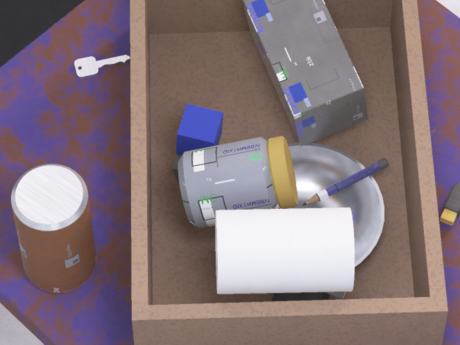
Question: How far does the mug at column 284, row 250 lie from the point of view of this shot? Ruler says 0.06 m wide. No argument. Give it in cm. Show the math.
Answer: Real span ≈ 6.0 cm (your figure)
Edge pixels: (284, 209), (285, 292)
Span in the image = sqrt((285 - 284)^2 + (292 - 209)^2) = 83 px
Focal length ≈ 2030 px
Distance from the camera = focal length * real span / span in the image = 2030 * 6.0 / 83 = 146.7 cm
